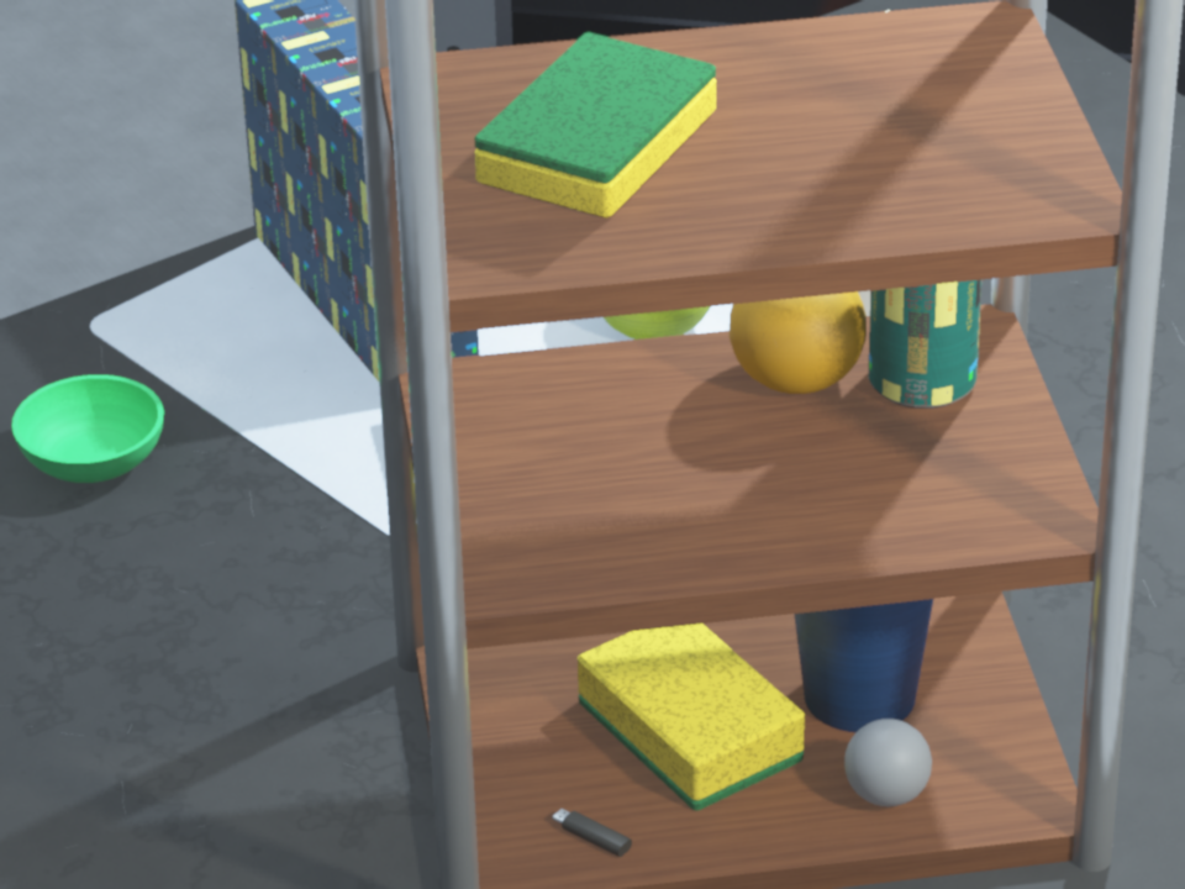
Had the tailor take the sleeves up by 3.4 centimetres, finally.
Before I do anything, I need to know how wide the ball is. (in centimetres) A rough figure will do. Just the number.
4
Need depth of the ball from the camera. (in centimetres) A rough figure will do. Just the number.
180
